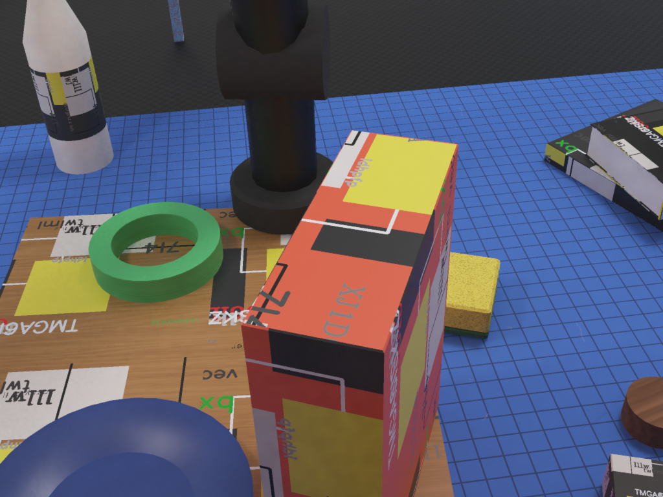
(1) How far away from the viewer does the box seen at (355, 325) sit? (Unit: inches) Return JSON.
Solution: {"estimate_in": 13.3}
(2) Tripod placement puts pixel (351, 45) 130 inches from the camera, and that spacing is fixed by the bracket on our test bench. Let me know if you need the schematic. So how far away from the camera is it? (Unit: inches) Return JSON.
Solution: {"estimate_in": 130}
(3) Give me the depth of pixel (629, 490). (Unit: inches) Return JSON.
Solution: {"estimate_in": 19.5}
